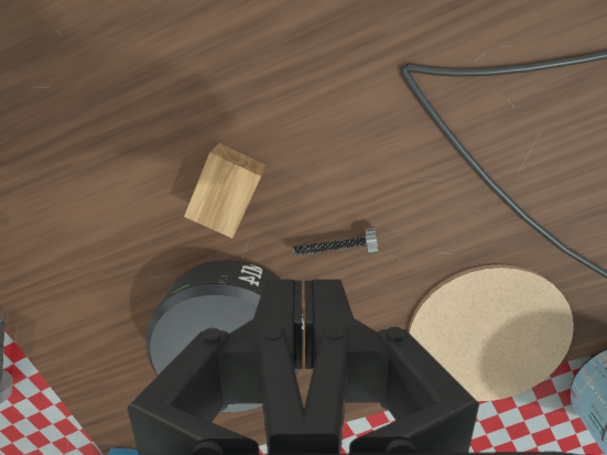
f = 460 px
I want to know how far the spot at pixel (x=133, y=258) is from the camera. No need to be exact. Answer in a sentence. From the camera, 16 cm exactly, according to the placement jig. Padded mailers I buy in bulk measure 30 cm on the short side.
You said it's 16 cm.
